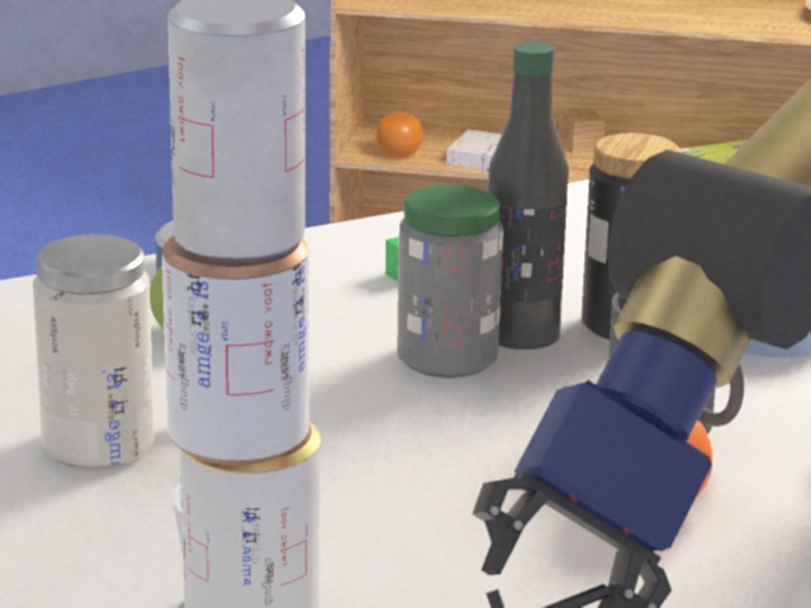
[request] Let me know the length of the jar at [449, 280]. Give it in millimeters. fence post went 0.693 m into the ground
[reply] 141 mm
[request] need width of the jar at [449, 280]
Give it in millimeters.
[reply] 74 mm
